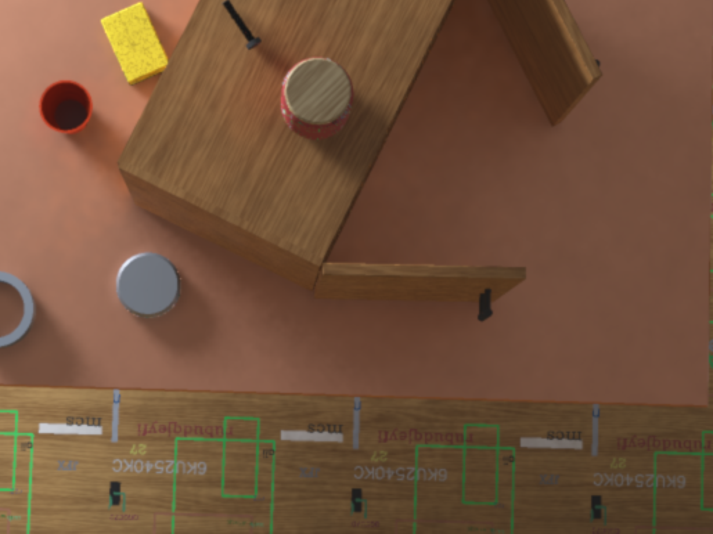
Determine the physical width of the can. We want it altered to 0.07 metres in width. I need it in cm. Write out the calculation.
Distance from the camera ≈ 378.8 cm
Opposite edges: (116, 285), (180, 285)
Apparent size = 180 - 116 = 64 px
Focal length ≈ 2880 px
Real size = distance from the camera · apparent size / focal length = 378.8 · 64 / 2880 = 8.4 cm
